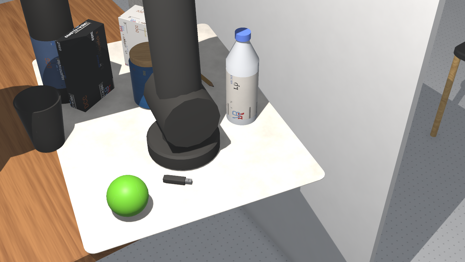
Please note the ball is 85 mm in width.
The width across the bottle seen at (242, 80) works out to 78 mm.
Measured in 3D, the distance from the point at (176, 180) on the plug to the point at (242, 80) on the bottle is 283 mm.
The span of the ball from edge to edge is 85 mm.
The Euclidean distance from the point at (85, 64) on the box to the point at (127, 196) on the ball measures 426 mm.
